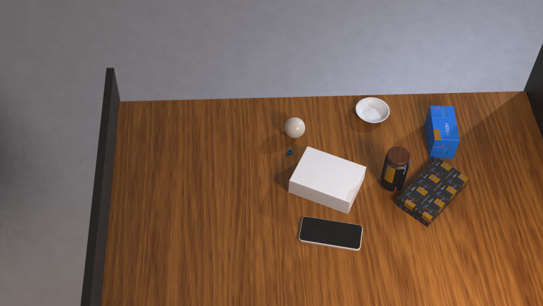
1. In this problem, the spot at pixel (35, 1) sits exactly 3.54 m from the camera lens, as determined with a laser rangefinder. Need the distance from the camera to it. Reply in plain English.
From what you told me, 3.54 m.
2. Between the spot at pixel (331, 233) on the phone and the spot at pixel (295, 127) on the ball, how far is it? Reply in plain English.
I get 0.3 m.
